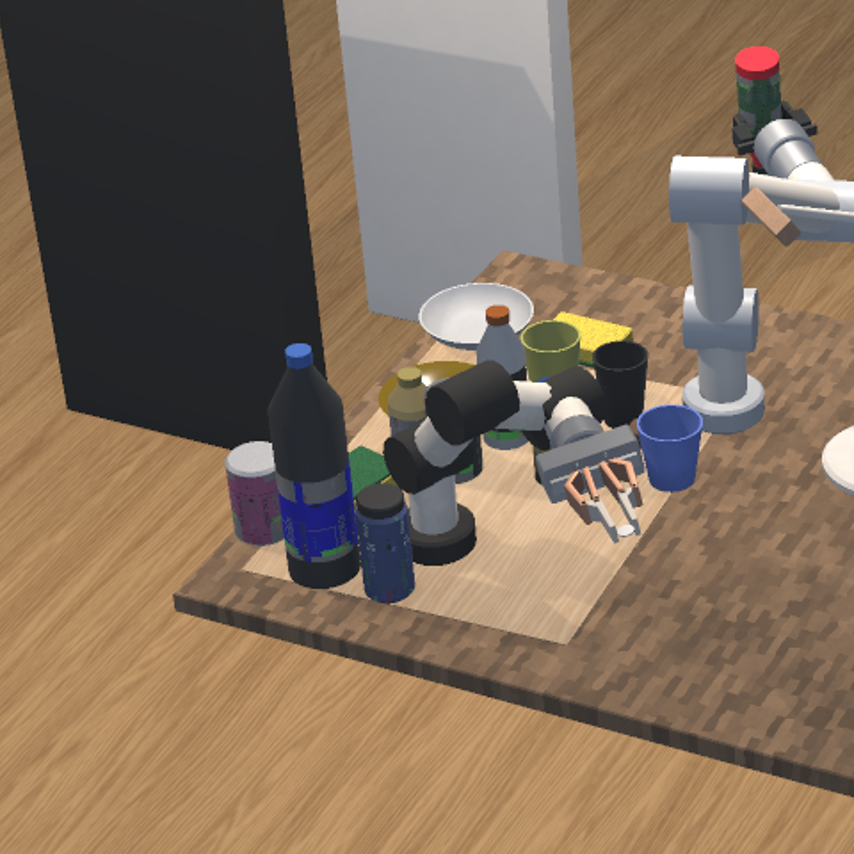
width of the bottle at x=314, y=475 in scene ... 8 cm.
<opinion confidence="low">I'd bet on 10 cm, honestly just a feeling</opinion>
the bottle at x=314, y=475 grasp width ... 8 cm.
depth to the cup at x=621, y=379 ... 374 cm.
